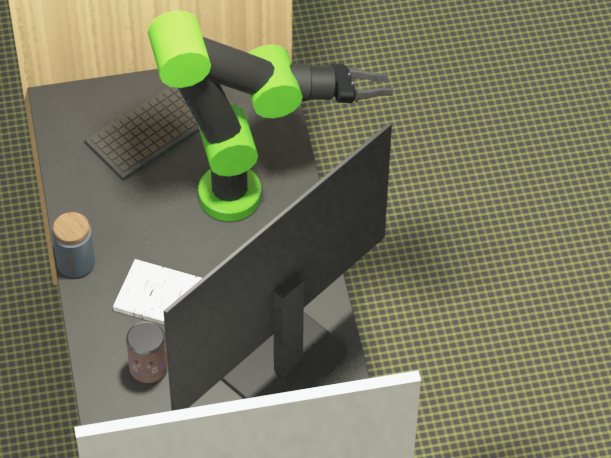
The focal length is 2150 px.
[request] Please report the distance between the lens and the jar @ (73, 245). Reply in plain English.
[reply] The range from the camera to the jar @ (73, 245) is 4.17 m.
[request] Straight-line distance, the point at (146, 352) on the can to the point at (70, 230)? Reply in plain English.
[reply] Measured point to point, the point at (146, 352) on the can and the point at (70, 230) are 0.31 m apart.
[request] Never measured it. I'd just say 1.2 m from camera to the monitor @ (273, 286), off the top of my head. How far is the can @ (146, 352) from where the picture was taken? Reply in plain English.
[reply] Seen from the camera, the can @ (146, 352) lies at a depth of 4.03 m.
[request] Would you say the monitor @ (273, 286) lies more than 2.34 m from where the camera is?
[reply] Yes.
